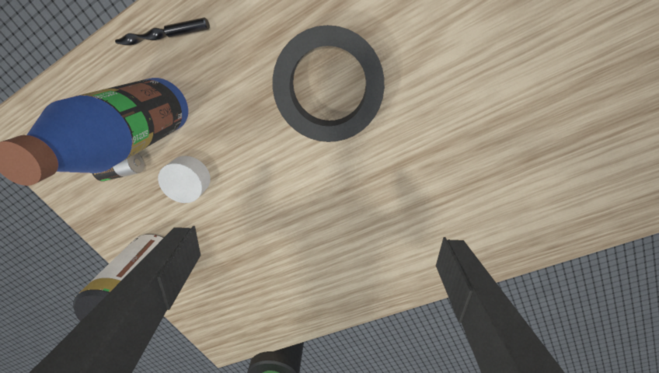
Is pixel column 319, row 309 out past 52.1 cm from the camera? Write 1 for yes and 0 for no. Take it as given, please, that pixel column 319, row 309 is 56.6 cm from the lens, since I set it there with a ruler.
1
